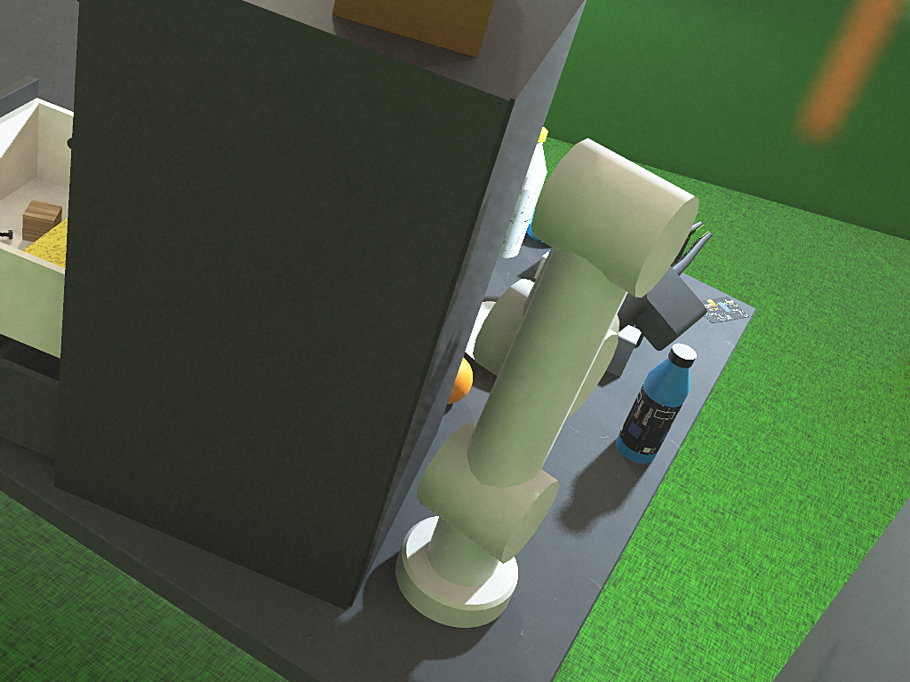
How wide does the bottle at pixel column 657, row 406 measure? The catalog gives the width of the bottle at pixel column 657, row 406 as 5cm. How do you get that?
True span = 5.0 cm (your figure)
So the width is 5.0 cm.
